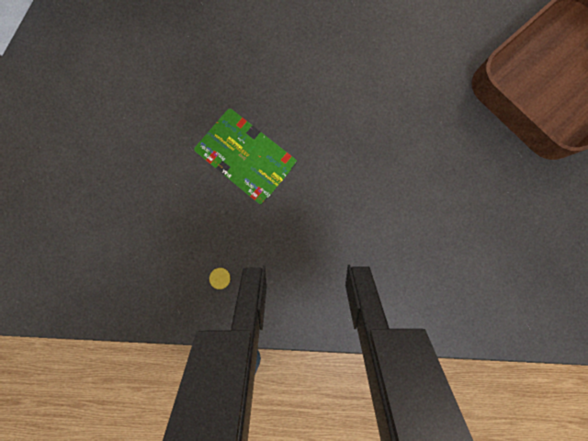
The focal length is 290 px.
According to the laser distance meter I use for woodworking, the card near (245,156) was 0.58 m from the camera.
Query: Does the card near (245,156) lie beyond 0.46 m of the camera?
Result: yes
